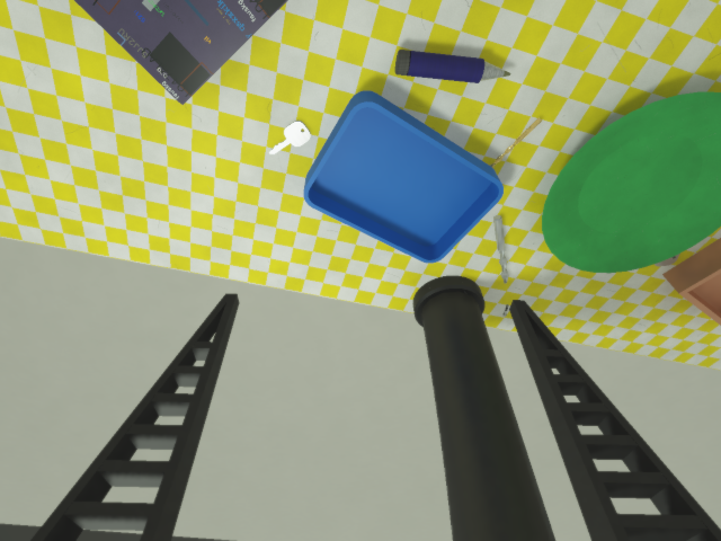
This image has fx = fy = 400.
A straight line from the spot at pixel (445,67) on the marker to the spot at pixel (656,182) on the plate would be 26 centimeters long.
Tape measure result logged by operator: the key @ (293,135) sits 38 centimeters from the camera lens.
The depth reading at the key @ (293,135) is 38 centimeters.
